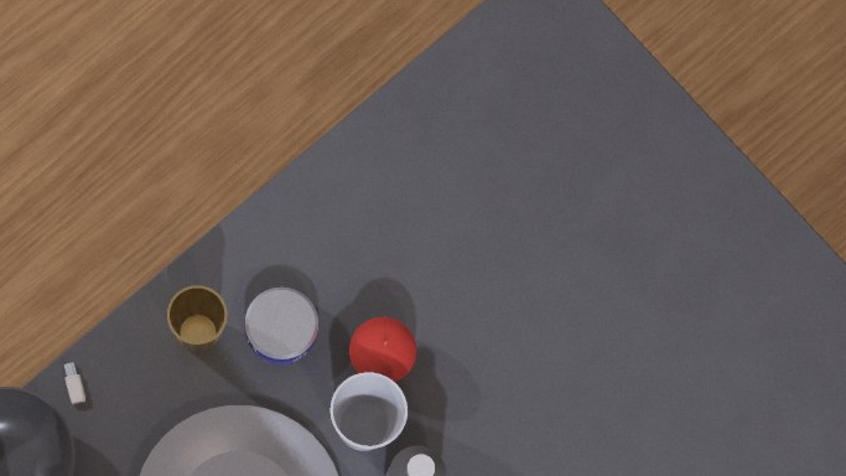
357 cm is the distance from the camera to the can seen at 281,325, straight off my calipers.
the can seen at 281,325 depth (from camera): 357 cm.
